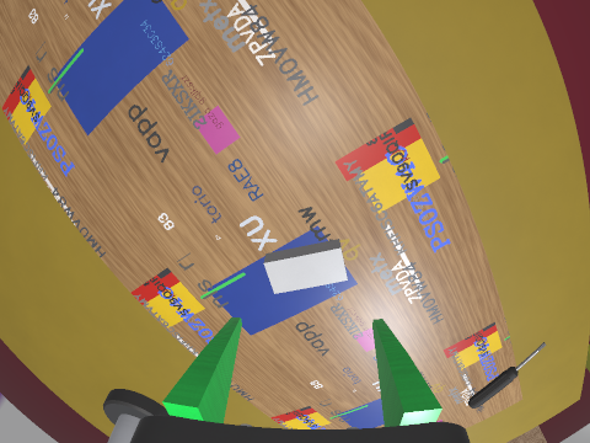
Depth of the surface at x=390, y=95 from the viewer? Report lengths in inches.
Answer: 6.6 in
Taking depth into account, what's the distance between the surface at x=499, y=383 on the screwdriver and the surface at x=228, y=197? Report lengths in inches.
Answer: 12.4 in
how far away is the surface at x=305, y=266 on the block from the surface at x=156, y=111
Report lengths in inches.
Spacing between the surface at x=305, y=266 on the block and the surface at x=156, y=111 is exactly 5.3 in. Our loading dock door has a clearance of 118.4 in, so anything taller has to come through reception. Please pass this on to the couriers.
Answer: 5.3 in
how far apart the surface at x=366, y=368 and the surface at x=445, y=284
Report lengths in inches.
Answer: 4.1 in
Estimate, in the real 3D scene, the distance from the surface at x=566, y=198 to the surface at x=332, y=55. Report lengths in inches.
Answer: 8 in
